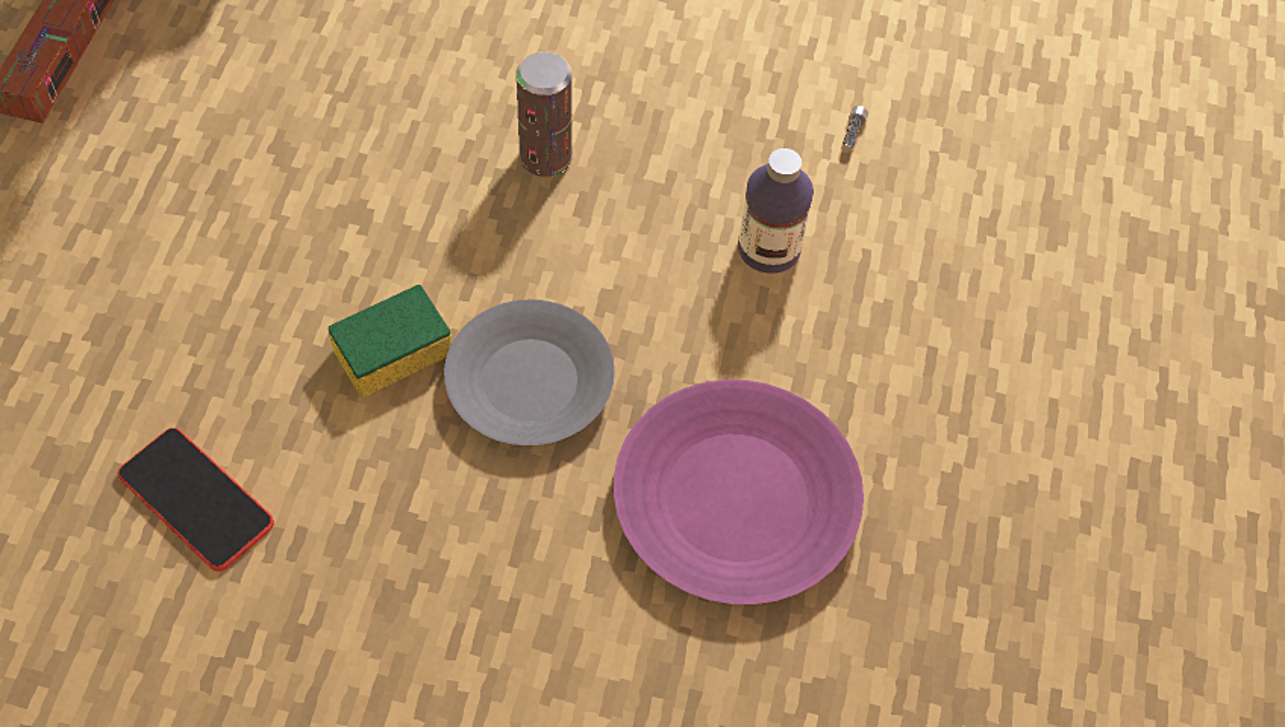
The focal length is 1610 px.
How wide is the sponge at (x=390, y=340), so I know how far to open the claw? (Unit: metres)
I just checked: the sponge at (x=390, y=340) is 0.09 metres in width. 0.09 metres.
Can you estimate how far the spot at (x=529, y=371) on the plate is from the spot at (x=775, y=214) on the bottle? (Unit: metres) 0.25 metres.
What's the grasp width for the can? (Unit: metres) 0.05 metres.
